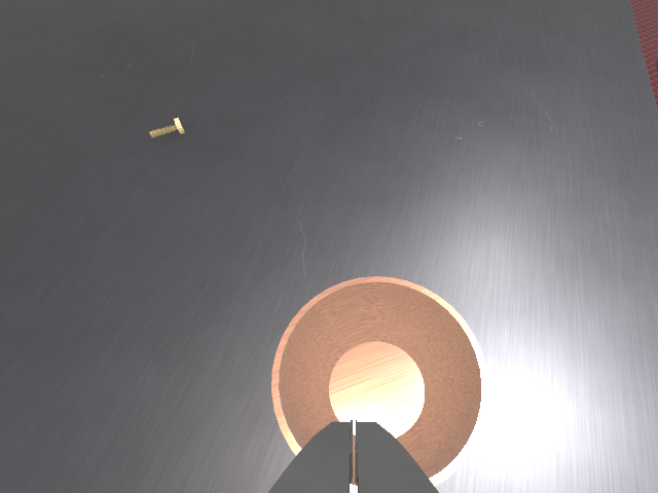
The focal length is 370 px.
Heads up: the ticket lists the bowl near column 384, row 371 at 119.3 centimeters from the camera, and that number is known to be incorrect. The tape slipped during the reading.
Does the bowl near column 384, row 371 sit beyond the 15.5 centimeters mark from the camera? Yes
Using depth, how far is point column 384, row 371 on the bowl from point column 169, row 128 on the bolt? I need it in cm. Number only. 24.3
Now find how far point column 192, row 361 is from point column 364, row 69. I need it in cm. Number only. 28.4
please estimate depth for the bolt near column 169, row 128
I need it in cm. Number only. 29.8
